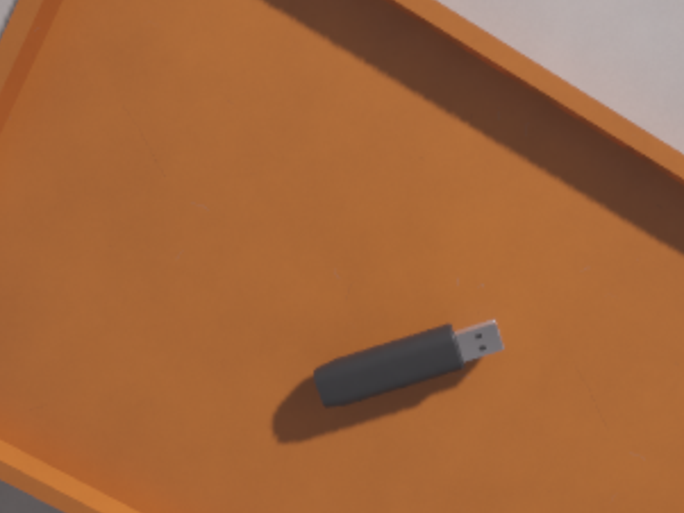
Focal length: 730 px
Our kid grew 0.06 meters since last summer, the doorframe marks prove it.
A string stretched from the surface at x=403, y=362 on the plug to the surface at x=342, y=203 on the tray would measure 0.047 meters.
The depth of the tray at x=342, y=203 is 0.206 meters.
